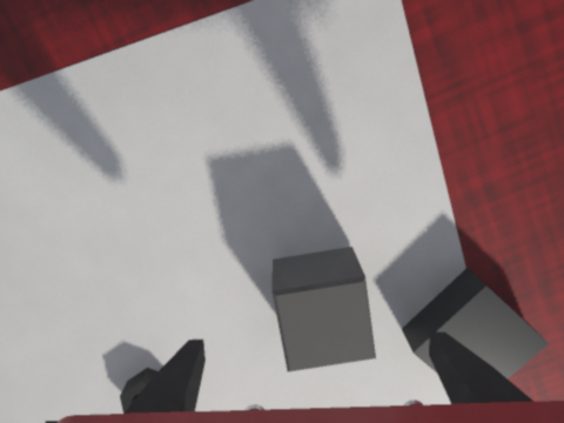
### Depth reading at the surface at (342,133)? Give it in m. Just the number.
0.173

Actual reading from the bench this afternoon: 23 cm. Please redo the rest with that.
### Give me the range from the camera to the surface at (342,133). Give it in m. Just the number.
0.23

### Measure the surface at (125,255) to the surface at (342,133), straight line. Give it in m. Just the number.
0.126

